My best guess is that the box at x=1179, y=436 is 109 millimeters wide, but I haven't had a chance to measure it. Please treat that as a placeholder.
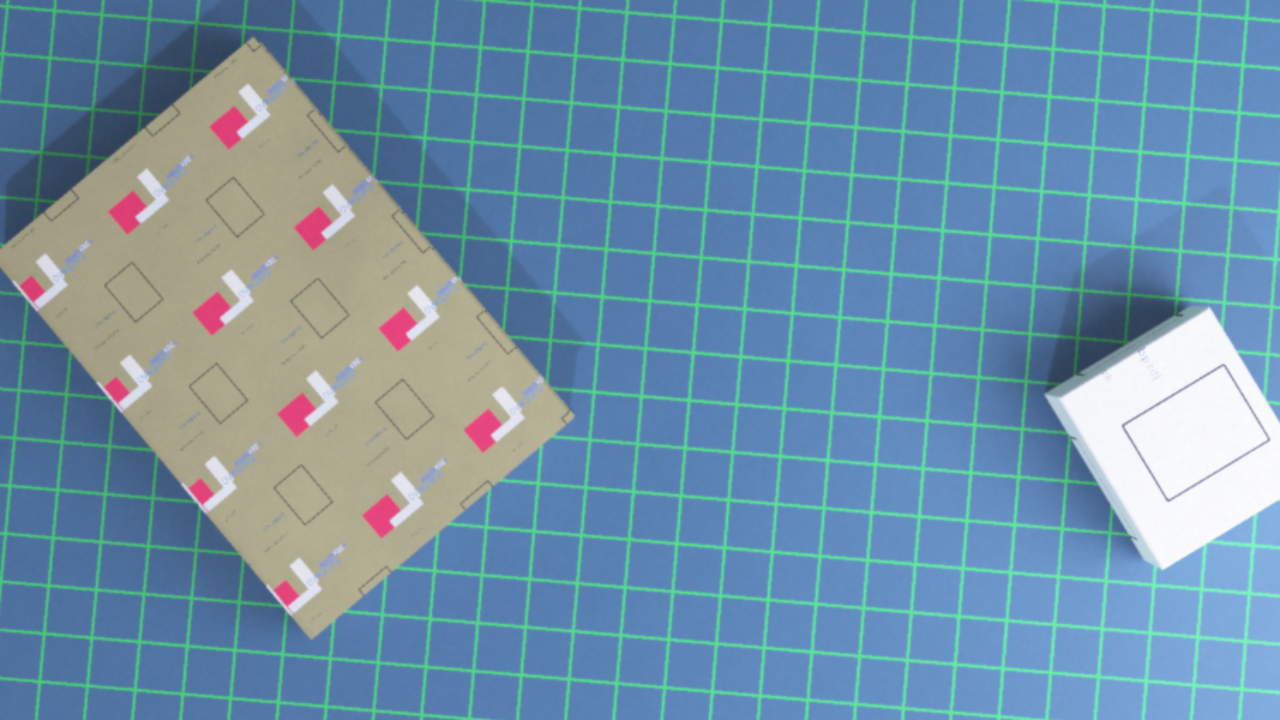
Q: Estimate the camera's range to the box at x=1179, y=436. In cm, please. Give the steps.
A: Actual size ≈ 7.4 cm
Endpoints: (1100, 483), (1257, 388)
Size in pixels = √((1257 - 1100)² + (483 - 388)²) = 184 px
Focal length ≈ 2900 px
Distance from the camera = focal length · actual size / size in pixels = 2900 · 7.4 / 184 = 116.6 cm
